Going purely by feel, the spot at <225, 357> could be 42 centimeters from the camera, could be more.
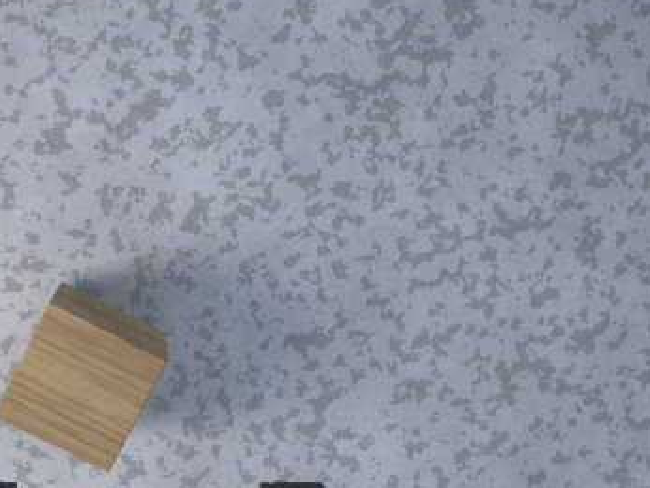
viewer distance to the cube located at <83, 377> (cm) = 37.5
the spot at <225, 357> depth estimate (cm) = 45.1
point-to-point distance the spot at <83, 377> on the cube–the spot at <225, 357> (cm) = 9.5
